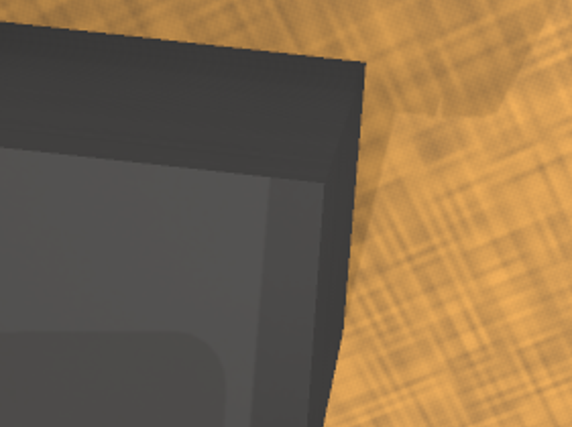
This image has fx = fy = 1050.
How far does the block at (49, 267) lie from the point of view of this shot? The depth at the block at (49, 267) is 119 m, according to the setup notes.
119 m can't be right. It looks like about 119 mm.
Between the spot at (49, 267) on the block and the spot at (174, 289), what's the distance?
14 mm.
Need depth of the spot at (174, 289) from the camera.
118 mm.
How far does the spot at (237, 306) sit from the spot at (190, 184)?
15 mm.
